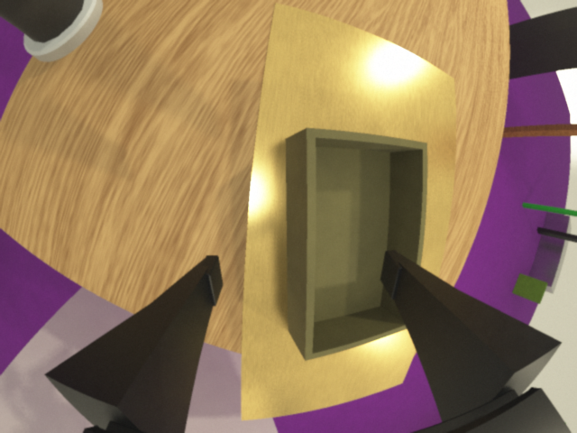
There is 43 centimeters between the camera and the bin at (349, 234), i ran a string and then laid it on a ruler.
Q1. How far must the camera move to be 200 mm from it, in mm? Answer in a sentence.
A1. That would be 230 mm.

